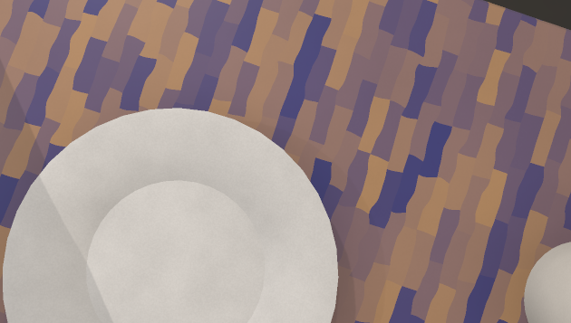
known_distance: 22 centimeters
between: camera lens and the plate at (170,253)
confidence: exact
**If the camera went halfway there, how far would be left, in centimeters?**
11 cm

